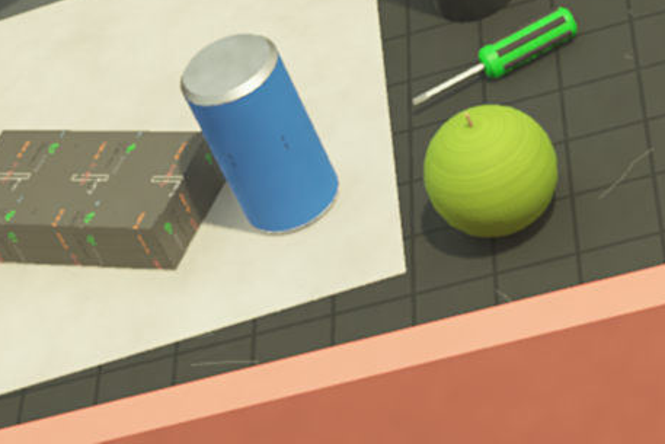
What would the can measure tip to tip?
0.13 m
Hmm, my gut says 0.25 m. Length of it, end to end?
0.13 m
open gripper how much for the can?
0.07 m
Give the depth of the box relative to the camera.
1.49 m
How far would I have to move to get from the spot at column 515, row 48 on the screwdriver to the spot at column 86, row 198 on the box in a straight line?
0.3 m
